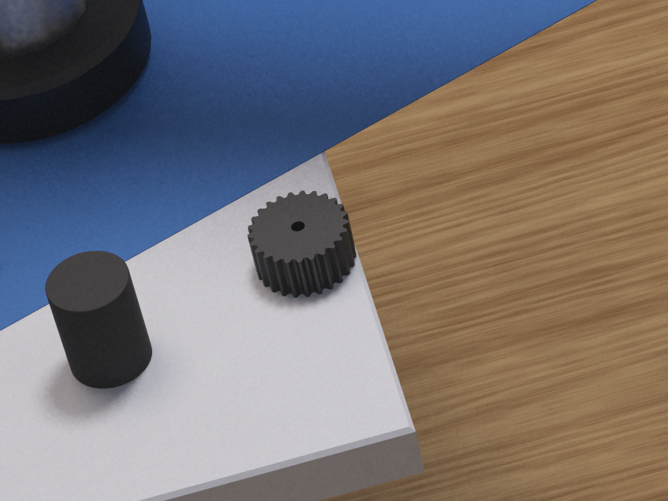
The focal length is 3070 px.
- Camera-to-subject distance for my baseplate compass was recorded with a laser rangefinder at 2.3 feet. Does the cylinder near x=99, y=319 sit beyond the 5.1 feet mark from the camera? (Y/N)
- N.
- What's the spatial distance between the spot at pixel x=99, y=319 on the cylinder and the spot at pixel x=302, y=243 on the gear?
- Around 0.3 feet.
